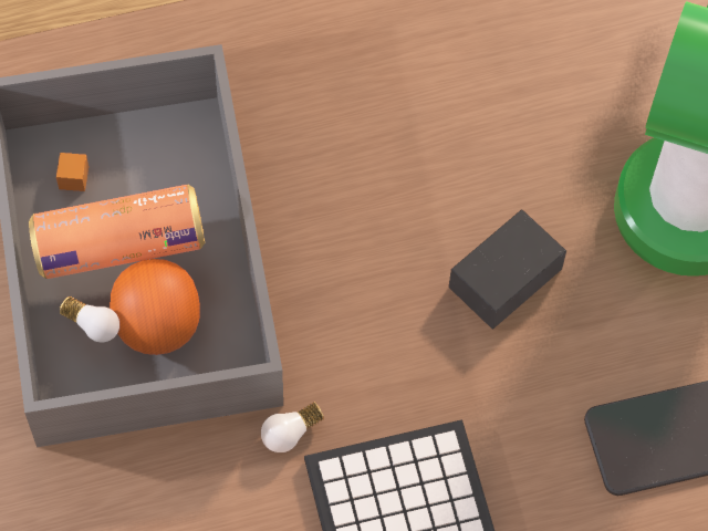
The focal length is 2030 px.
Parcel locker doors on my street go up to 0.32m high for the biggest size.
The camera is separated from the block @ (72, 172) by 1.7m.
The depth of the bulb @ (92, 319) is 1.59m.
